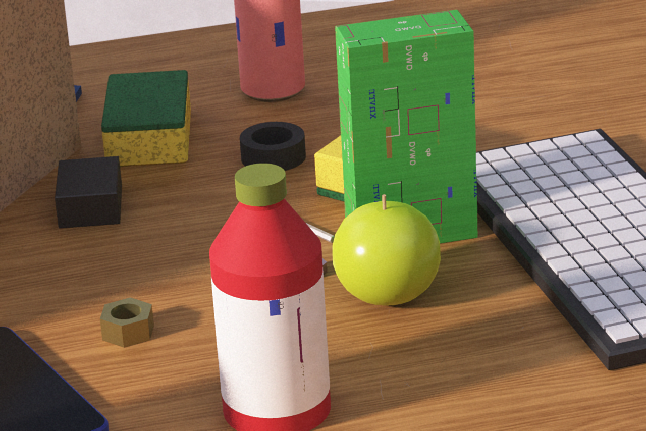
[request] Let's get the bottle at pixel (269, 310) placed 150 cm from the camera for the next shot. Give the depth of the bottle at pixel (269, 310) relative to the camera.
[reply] I'd estimate 126 cm.
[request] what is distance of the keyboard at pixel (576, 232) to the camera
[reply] The camera is 148 cm from the keyboard at pixel (576, 232).
